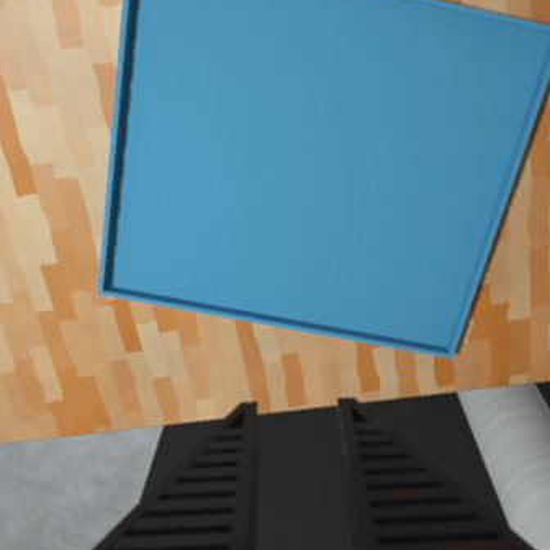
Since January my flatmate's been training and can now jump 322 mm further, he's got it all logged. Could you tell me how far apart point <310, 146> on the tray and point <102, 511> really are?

1147 mm

